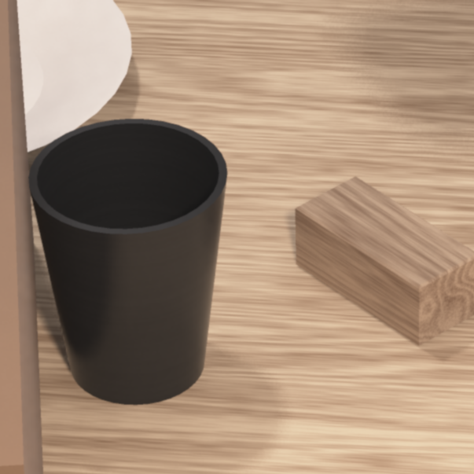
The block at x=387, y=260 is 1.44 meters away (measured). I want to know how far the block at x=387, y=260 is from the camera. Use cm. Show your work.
Depth = 144.0 cm, as given
So the depth is 144.0 cm.
